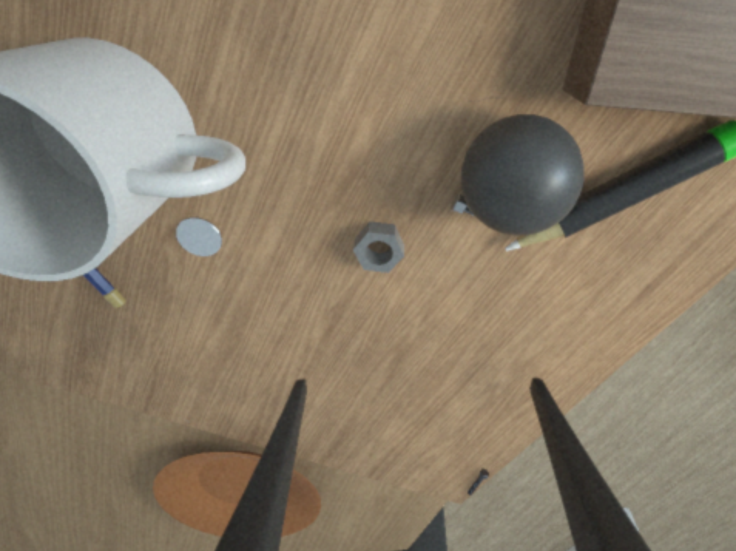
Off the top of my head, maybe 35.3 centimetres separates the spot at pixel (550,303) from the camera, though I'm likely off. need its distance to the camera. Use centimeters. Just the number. 27.9
